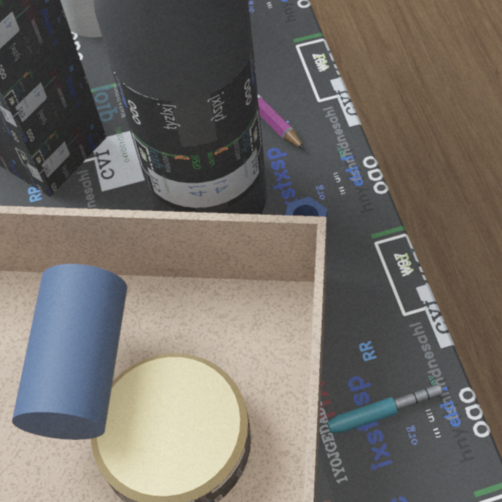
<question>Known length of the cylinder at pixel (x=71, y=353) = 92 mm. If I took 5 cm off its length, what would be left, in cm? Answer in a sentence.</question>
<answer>That would be 4.2 cm.</answer>
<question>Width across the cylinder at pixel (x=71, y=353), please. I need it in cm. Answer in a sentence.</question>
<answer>The cylinder at pixel (x=71, y=353) has a width of 4.6 cm.</answer>
